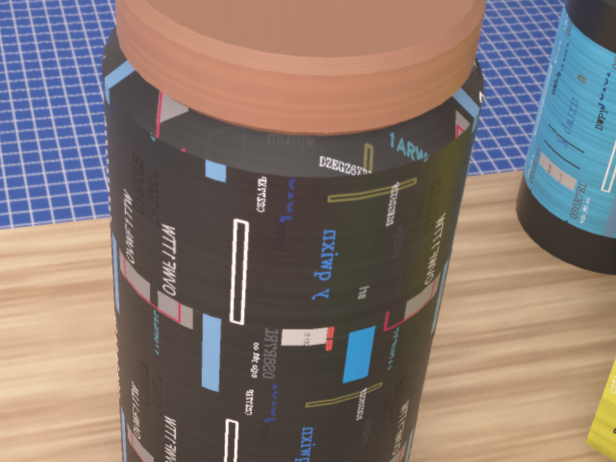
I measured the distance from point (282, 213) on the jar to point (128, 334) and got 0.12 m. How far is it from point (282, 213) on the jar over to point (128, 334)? 0.12 m
